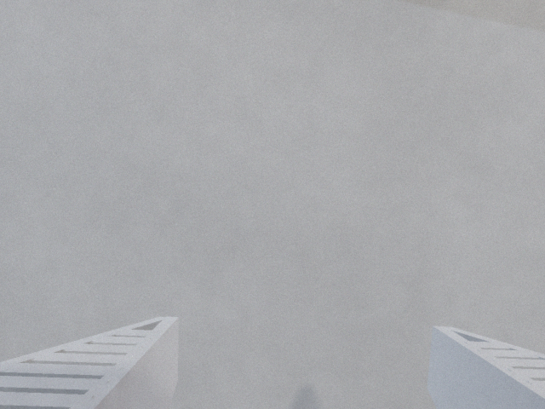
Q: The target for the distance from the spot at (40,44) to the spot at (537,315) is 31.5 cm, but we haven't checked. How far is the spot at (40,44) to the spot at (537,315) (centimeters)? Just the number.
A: 25.1
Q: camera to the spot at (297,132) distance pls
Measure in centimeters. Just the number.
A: 20
